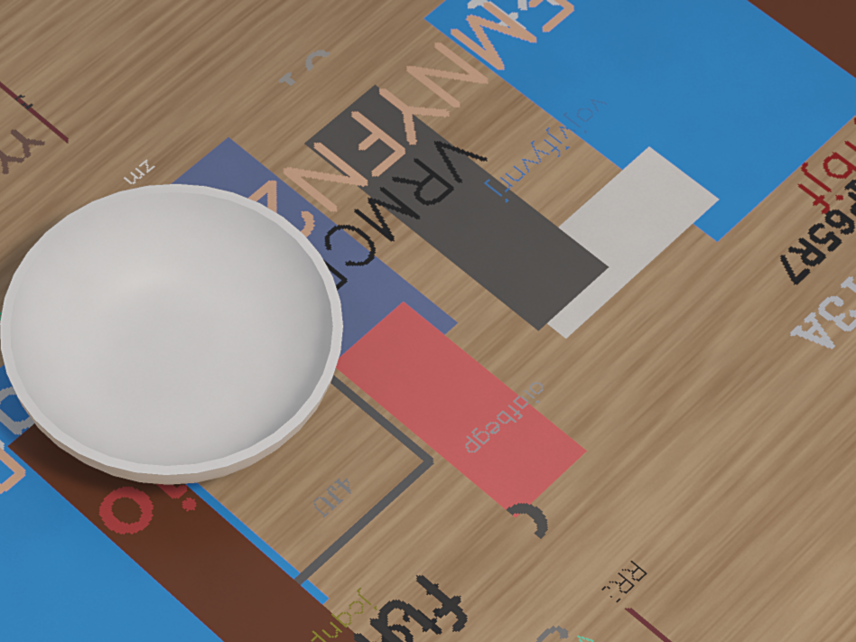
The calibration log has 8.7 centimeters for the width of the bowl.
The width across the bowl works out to 8.7 centimeters.
